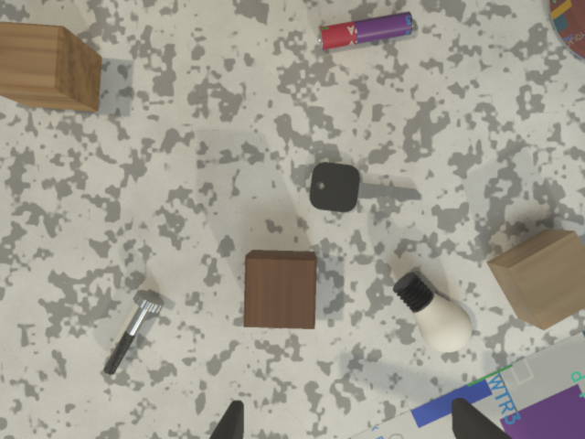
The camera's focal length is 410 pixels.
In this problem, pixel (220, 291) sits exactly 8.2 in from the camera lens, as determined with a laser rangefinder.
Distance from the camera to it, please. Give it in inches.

8.2 in.

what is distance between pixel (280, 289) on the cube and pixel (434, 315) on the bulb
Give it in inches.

2.8 in.

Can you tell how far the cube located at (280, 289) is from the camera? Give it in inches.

7 in.

